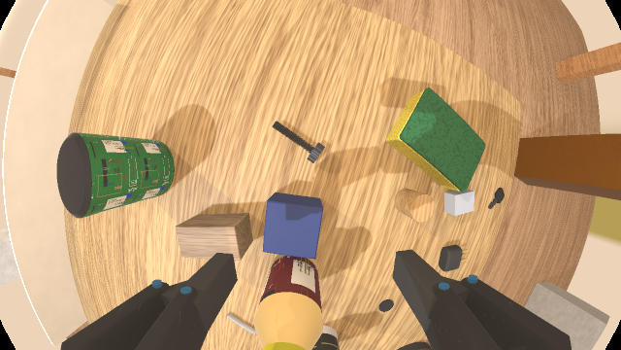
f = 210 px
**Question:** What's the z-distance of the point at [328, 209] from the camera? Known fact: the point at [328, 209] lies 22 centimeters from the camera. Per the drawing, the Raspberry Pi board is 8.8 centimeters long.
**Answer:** Using the given value, 22 centimeters.

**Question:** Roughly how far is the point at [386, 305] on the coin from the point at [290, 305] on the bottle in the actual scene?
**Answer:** 17.3 centimeters

